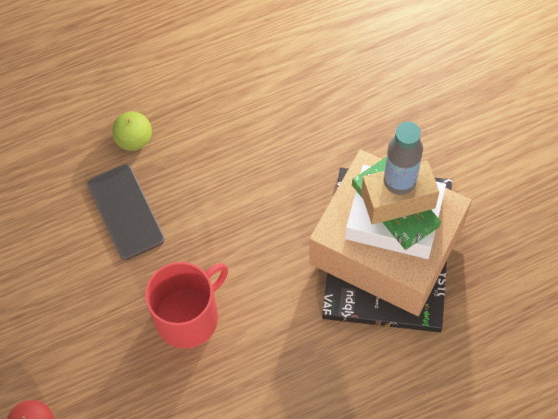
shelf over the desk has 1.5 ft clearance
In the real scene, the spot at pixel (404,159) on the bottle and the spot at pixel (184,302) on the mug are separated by 1.4 ft, point to point.
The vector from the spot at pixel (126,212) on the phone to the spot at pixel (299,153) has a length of 0.9 ft.
